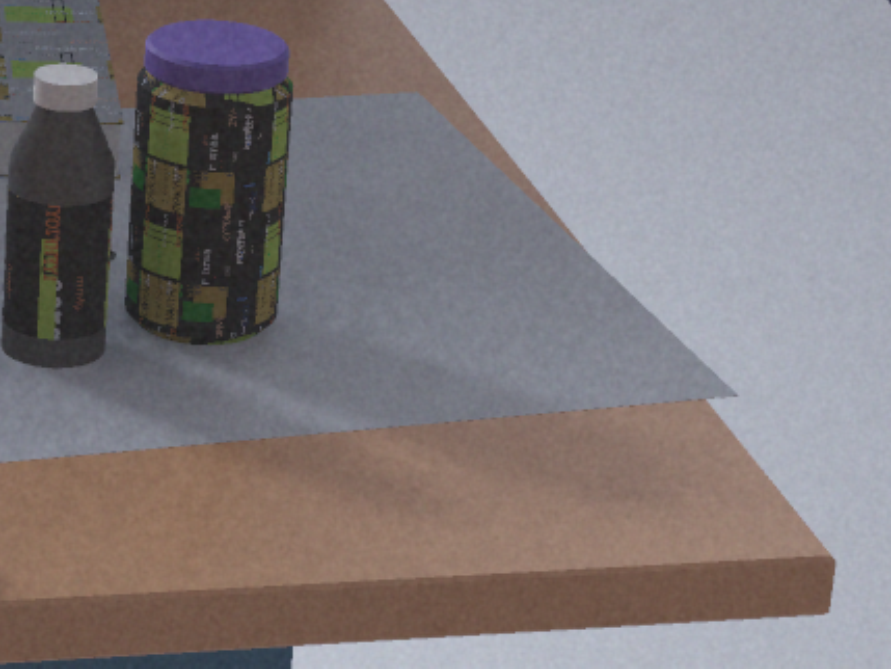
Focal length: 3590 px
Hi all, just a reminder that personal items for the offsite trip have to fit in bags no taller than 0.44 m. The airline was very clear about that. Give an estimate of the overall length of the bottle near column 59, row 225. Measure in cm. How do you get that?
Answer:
Distance from the camera ≈ 170.3 cm
Edge pixels: (53, 367), (65, 66)
Size in the image = √((65 - 53)² + (367 - 66)²) = 301 px
True size = distance from the camera · size in the image / focal length = 170.3 · 301 / 3590 = 14.3 cm
